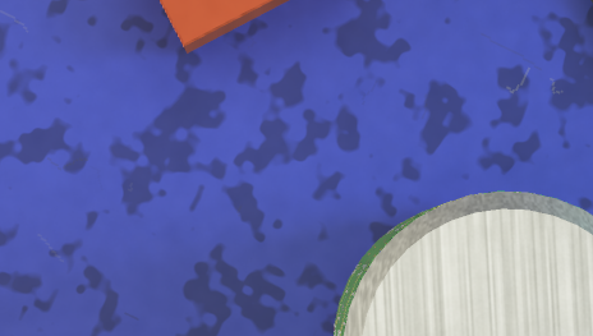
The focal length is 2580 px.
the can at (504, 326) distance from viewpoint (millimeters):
570
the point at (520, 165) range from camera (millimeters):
682
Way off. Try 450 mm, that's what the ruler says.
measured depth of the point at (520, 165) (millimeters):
450
